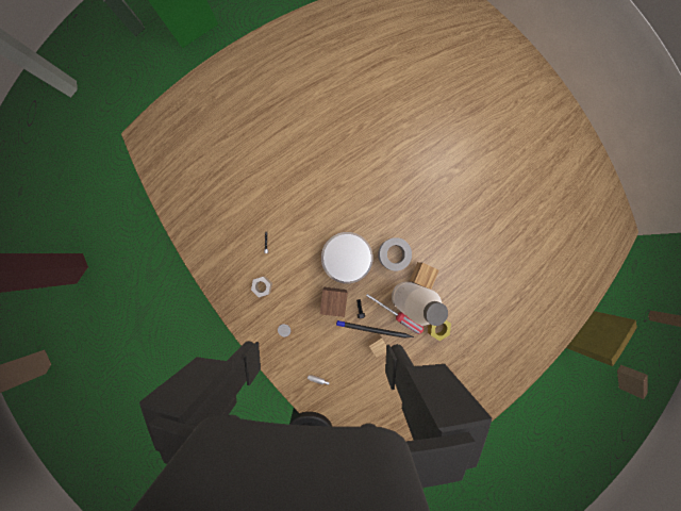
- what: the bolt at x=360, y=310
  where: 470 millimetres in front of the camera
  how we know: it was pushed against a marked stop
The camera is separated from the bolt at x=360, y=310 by 470 millimetres.
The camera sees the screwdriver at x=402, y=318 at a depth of 463 millimetres.
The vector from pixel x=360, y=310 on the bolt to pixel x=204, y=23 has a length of 1861 millimetres.
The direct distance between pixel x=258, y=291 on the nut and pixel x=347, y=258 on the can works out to 168 millimetres.
